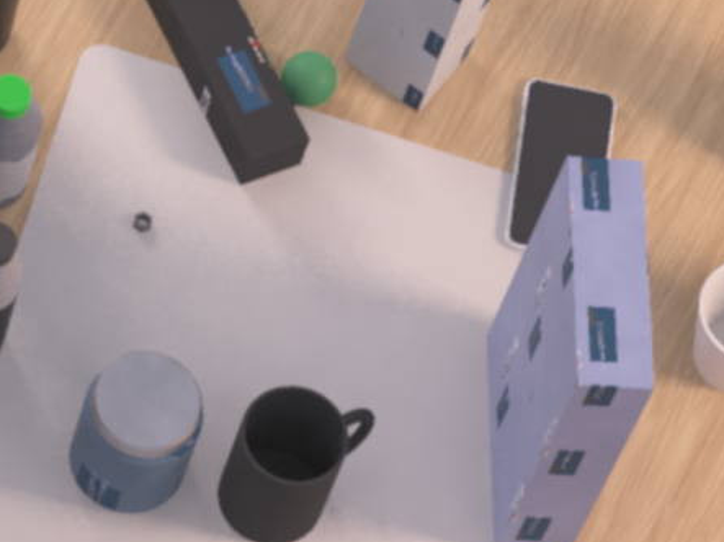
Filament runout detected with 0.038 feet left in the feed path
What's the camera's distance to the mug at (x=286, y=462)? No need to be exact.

14 feet

